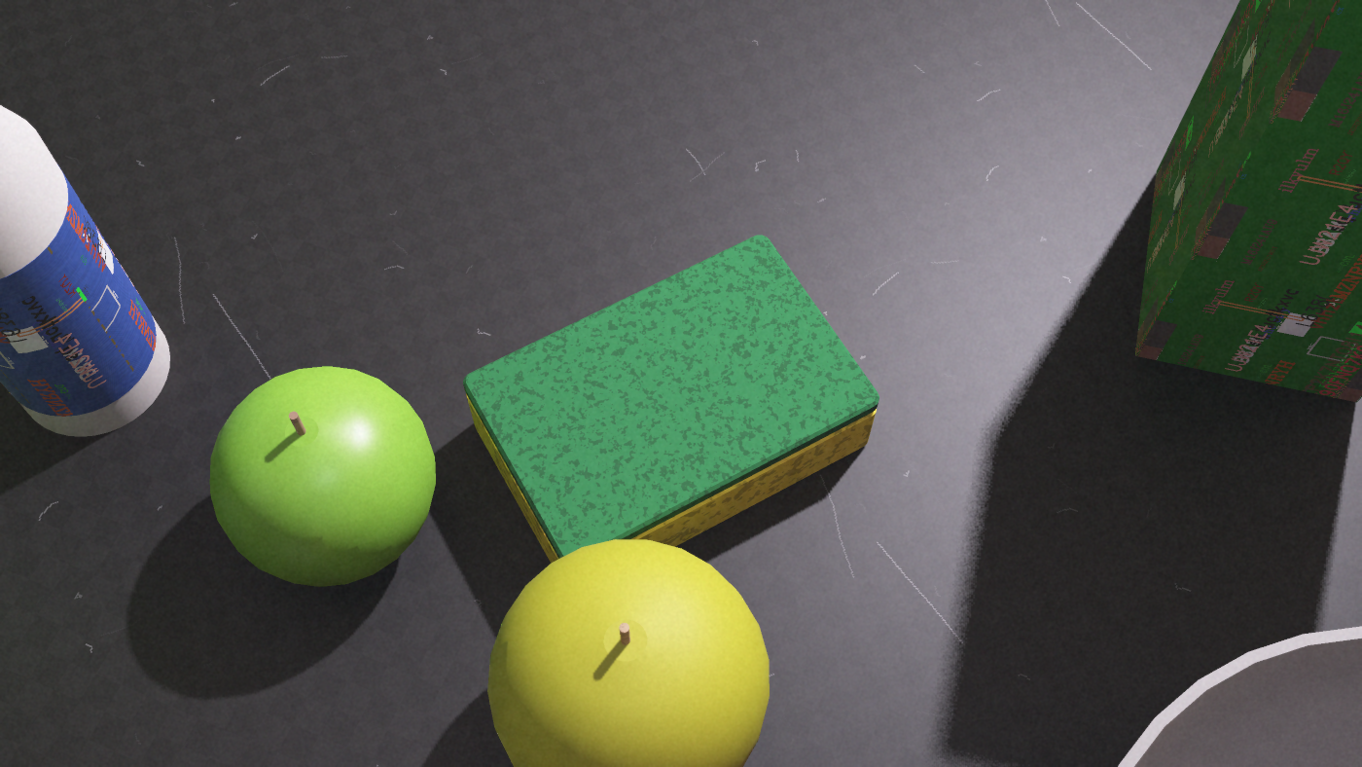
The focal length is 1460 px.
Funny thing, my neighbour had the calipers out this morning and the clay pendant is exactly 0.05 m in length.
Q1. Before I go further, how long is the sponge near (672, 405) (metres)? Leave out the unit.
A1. 0.112

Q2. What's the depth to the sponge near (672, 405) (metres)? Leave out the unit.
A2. 0.446

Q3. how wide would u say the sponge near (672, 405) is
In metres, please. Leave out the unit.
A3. 0.076

